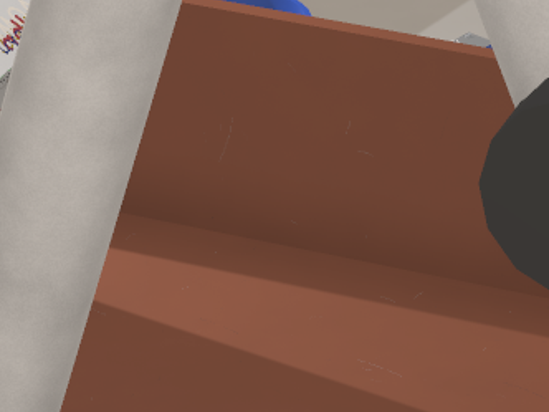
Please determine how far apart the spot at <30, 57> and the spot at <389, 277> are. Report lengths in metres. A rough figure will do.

0.57 m

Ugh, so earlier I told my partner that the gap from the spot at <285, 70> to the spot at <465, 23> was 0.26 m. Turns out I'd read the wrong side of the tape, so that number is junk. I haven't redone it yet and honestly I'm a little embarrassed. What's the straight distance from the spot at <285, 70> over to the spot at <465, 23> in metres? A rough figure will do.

1.86 m

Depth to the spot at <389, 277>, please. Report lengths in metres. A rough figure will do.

1.72 m

